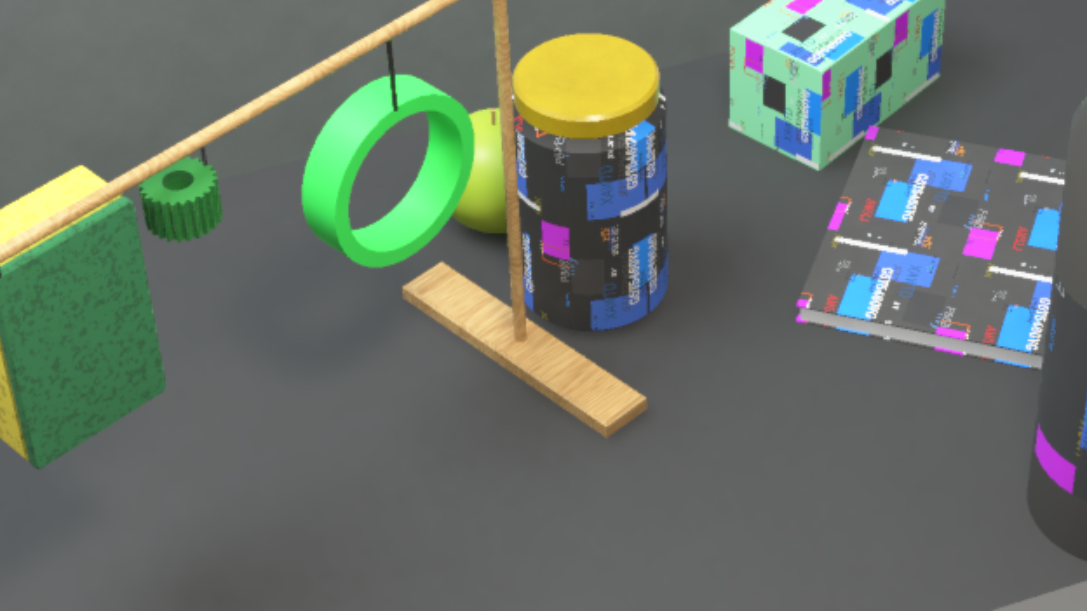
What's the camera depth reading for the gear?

Around 1068 mm

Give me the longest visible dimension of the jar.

Around 162 mm

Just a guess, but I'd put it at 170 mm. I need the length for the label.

Around 162 mm

